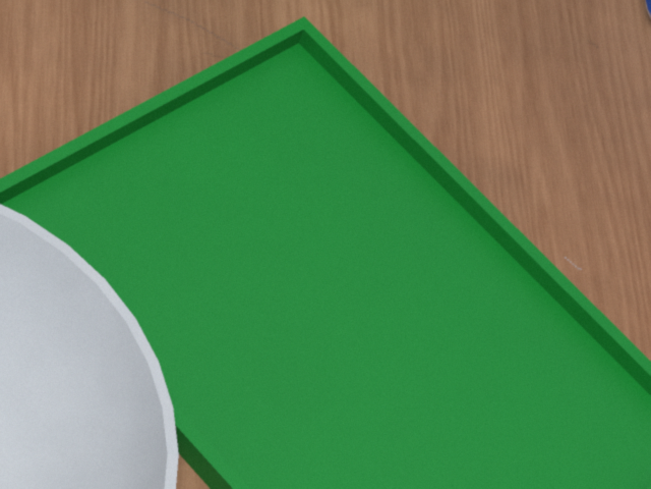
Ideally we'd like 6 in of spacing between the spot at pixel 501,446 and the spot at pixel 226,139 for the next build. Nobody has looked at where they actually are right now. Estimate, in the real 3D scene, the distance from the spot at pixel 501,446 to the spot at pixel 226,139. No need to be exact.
5 in

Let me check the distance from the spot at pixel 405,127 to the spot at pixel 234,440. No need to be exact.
5 in

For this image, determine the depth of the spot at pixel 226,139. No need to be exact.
28 in

